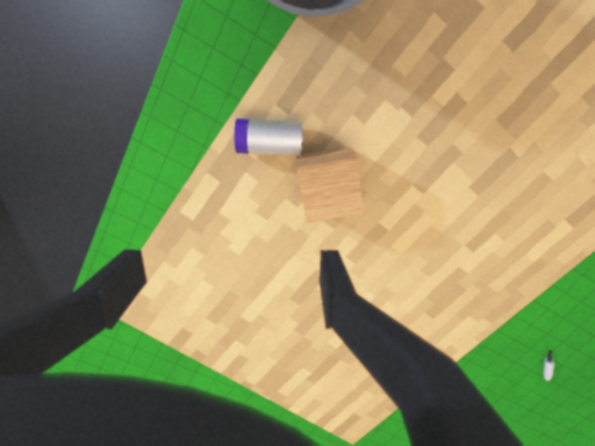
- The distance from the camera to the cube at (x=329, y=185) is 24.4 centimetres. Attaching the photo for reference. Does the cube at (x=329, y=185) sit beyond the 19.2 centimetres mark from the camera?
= yes
